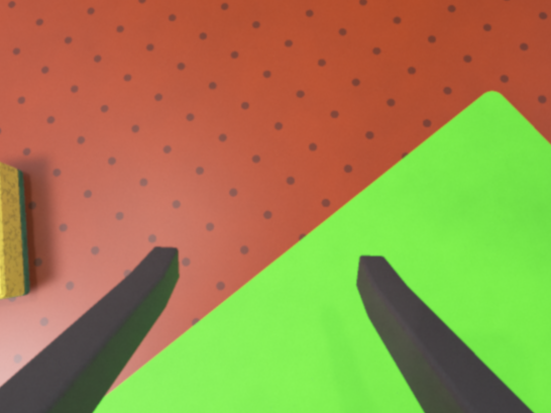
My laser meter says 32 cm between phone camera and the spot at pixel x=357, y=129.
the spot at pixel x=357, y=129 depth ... 32 cm.
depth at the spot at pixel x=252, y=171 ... 31.5 cm.
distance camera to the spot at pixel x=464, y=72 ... 32.7 cm.
